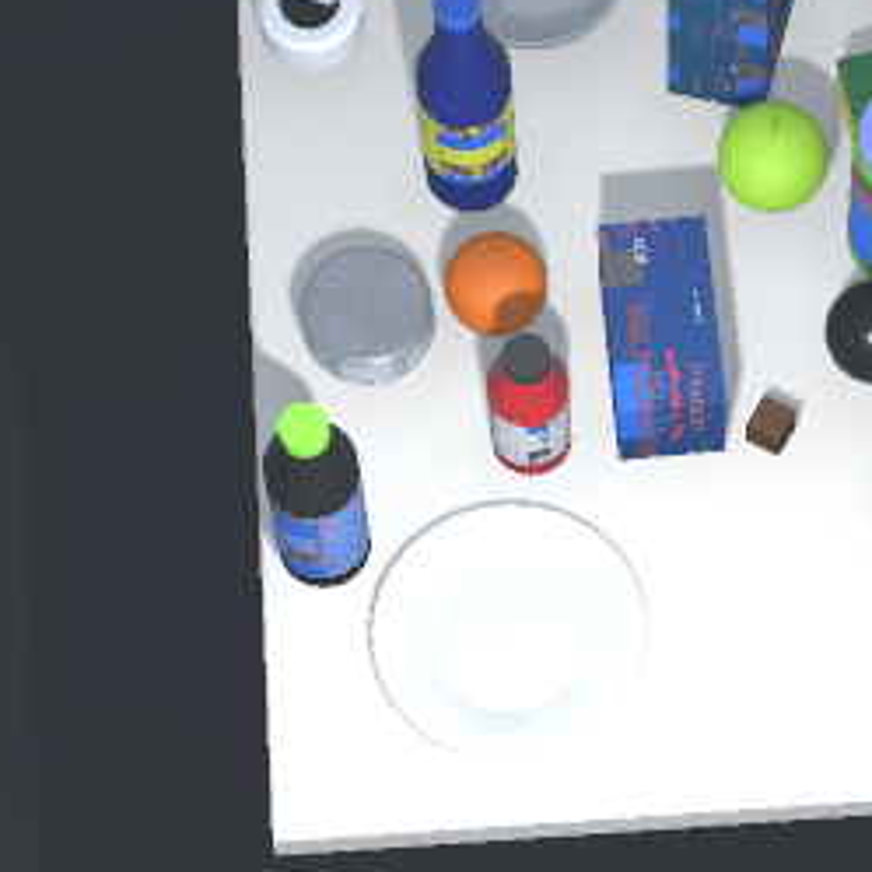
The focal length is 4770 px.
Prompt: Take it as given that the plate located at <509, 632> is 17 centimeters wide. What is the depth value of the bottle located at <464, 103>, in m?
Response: It's 2.98m away.

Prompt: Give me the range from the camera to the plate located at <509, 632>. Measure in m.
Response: That's 3m.

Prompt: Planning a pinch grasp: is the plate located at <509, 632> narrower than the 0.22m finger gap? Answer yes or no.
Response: yes

